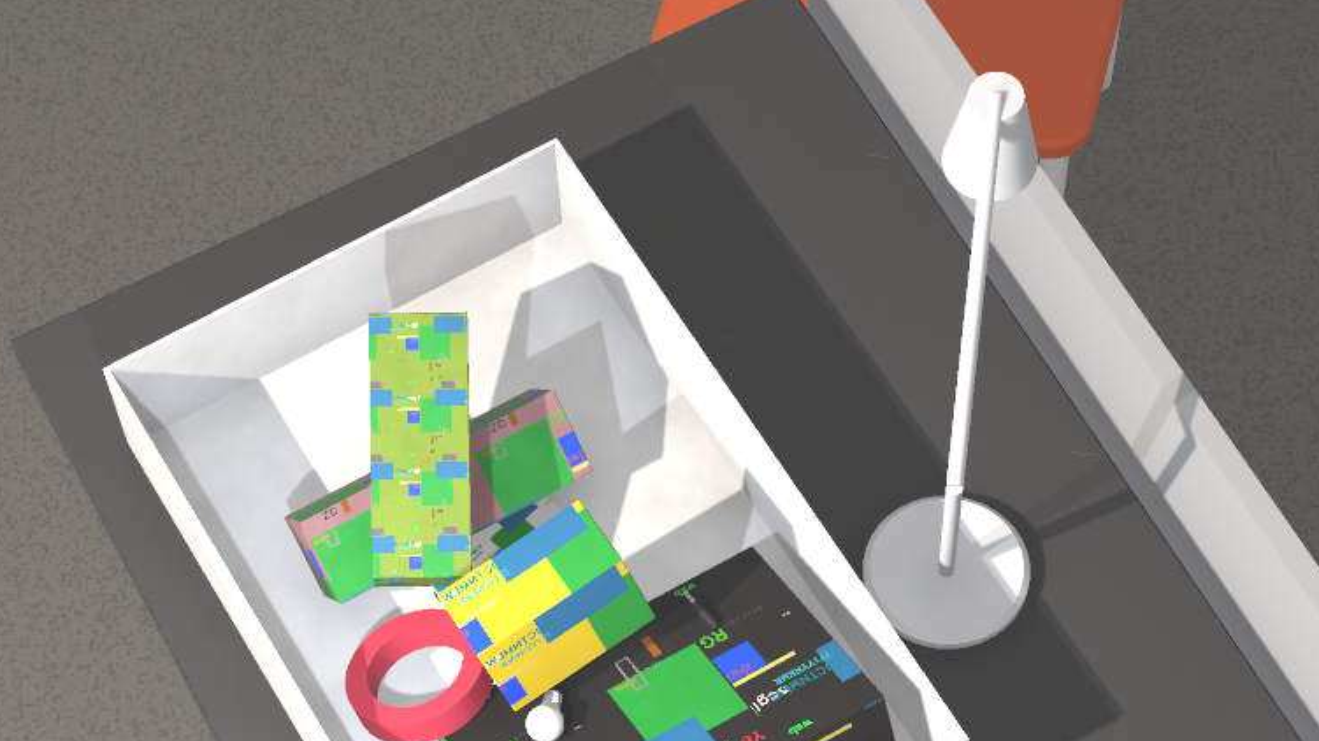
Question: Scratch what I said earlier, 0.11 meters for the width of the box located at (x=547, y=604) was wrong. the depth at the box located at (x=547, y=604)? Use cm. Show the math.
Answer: Actual size ~ 12.3 cm
Opposite edges: (477, 652), (620, 556)
Apparent size = sqrt((620 - 477)**2 + (652 - 556)**2) = 172 px
Focal length ~ 3540 px
Distance = focal length * actual size / apparent size = 3540 * 12.3 / 172 = 253.2 cm
